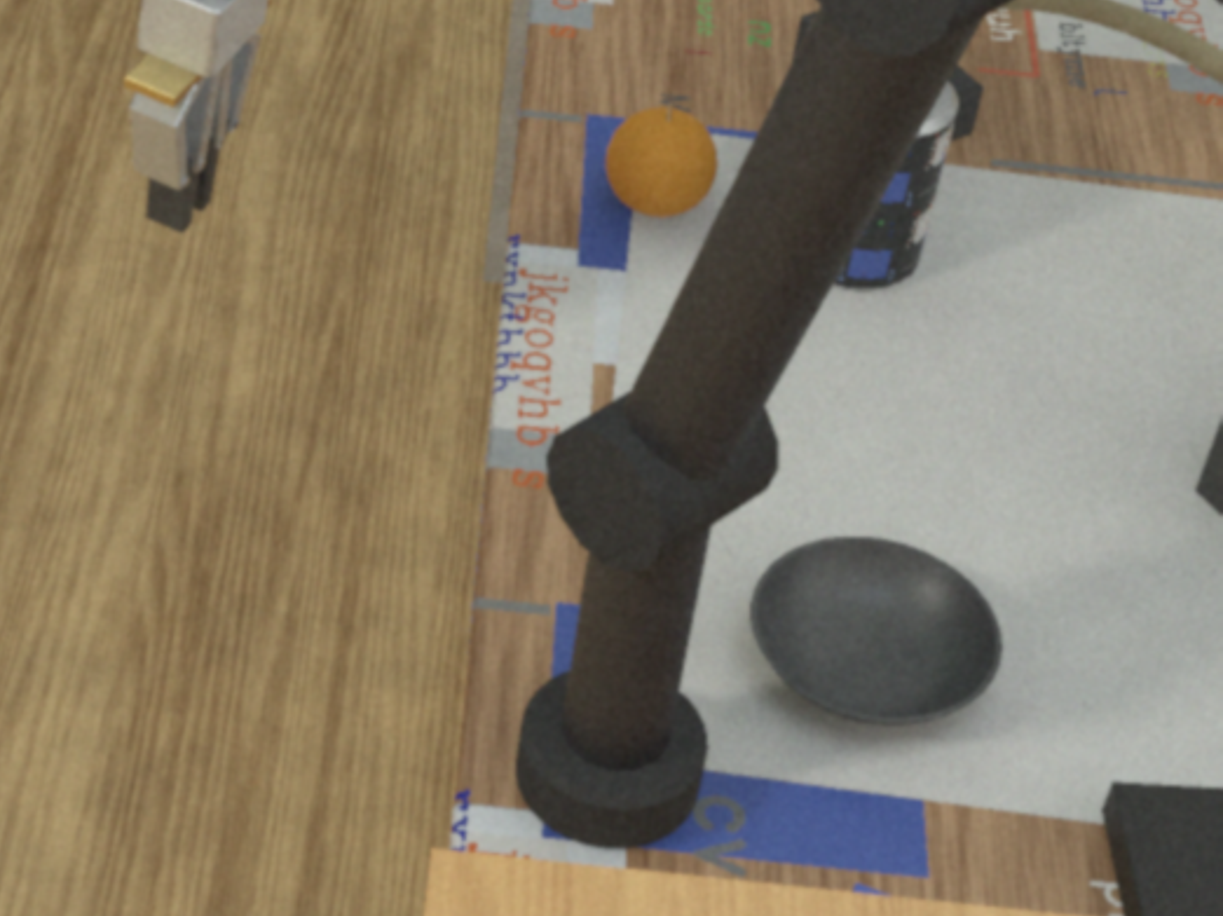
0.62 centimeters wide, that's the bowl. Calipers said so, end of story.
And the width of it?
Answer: That 0.62 centimeters doesn't fit this picture. I'd estimate 11 centimeters.
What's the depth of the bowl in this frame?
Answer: ~122 centimeters
